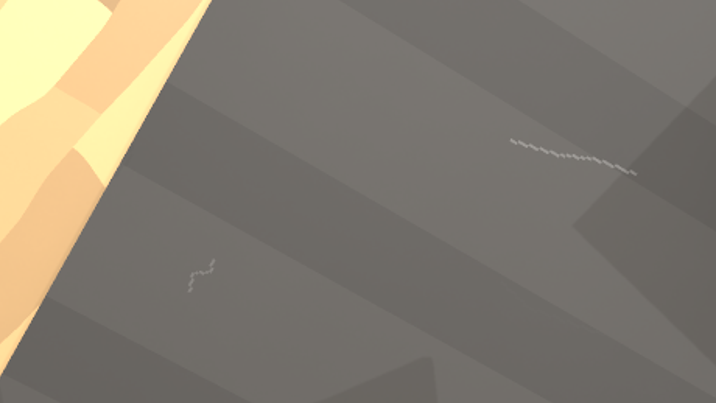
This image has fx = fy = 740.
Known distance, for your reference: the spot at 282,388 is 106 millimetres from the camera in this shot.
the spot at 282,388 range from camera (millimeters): 106
